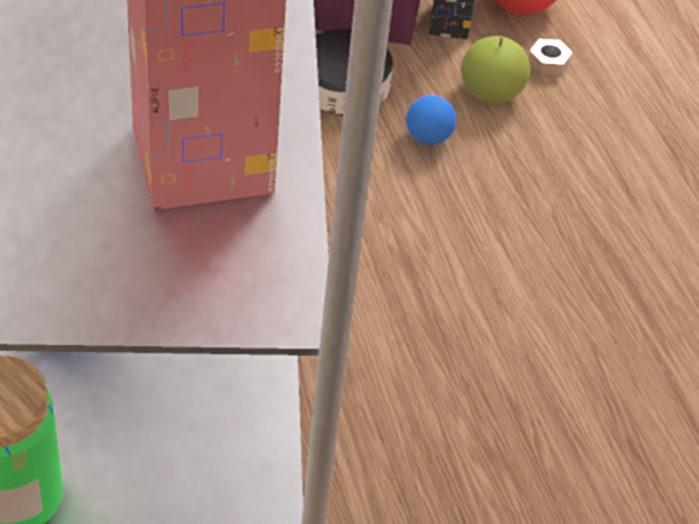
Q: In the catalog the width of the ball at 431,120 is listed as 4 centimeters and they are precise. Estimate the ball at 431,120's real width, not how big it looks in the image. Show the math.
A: Real size = 4.0 cm (given)
No estimate is needed, so the answer is 4.0 cm.
